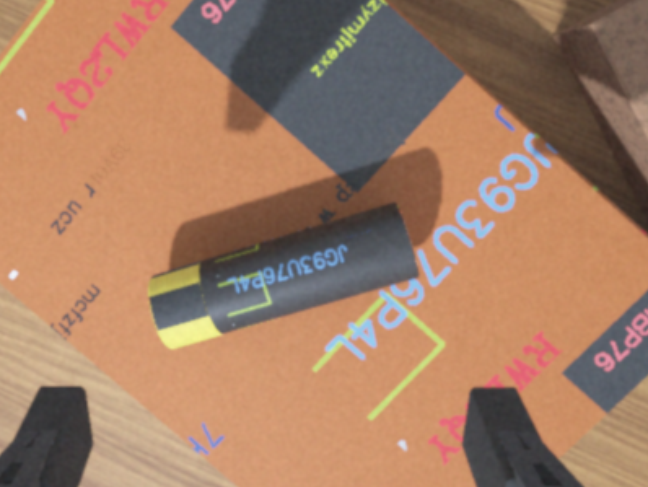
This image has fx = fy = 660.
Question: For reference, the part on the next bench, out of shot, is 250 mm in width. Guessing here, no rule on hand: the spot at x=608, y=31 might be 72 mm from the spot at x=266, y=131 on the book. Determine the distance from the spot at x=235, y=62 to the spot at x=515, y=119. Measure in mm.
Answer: 78 mm

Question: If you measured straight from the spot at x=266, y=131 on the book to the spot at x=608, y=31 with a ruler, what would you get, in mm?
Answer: 94 mm

